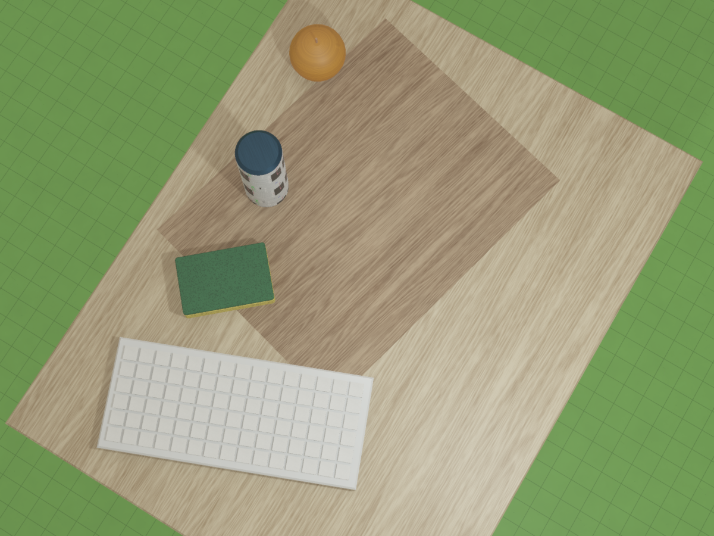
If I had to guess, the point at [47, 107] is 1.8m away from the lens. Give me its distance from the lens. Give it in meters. approximately 2.35m
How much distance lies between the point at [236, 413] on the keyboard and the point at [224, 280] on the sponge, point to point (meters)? approximately 0.16m
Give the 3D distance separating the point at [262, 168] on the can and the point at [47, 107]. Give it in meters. approximately 1.12m
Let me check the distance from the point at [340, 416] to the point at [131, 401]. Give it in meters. approximately 0.24m
